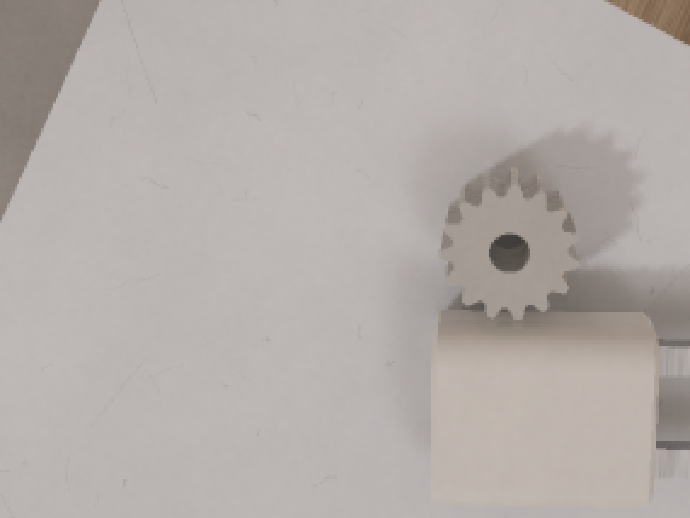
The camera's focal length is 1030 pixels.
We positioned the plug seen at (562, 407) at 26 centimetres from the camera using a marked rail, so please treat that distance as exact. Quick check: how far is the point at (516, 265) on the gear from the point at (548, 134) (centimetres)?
3.6 centimetres.
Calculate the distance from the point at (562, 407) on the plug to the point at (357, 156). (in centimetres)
8.5 centimetres.
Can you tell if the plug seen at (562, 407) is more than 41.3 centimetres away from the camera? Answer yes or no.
No.
